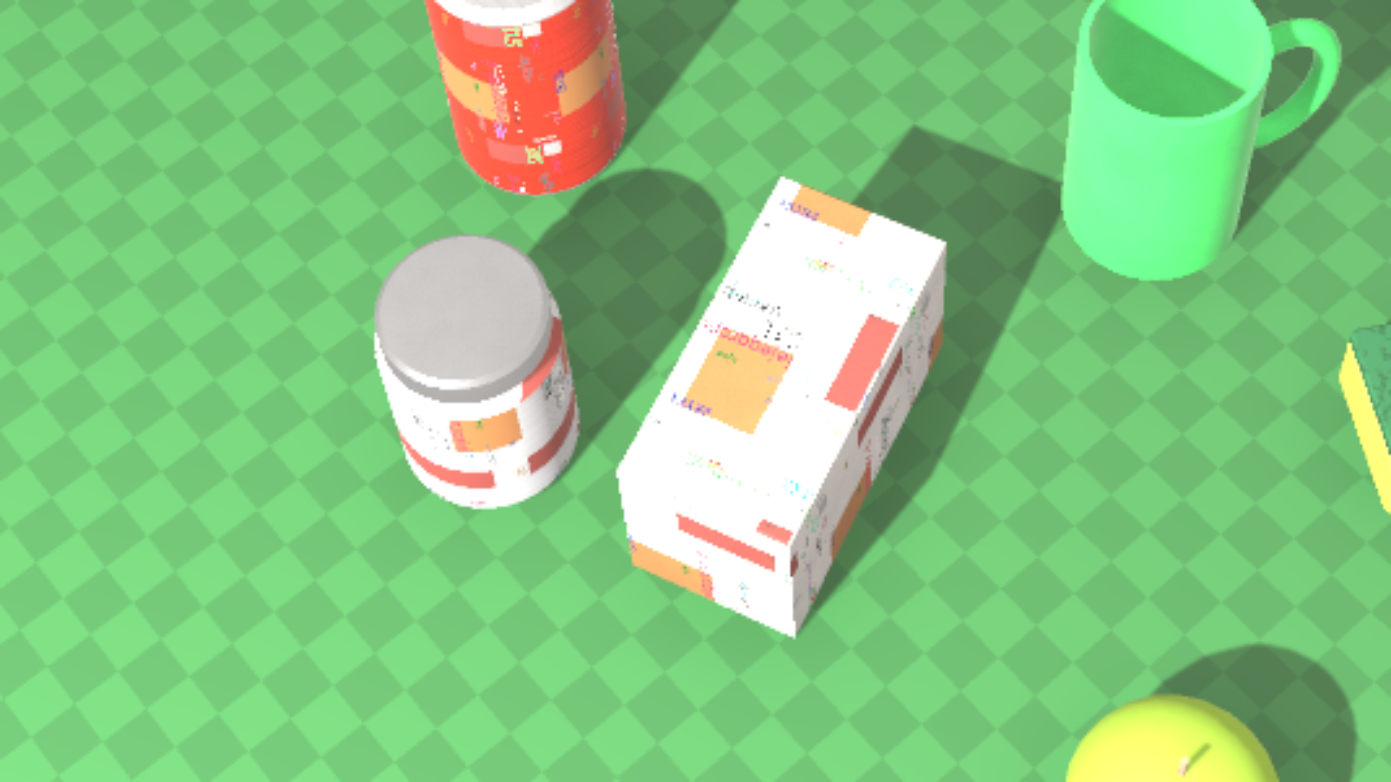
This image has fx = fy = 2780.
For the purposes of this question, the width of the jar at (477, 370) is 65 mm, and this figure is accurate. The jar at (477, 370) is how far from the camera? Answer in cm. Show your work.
Real span = 6.5 cm, as given
Edge pixels: (388, 393), (564, 349)
Span in the image = sqrt((564 - 388)^2 + (393 - 349)^2) = 181 px
Depth = focal length * real span / span in the image = 2780 * 6.5 / 181 = 99.8 cm
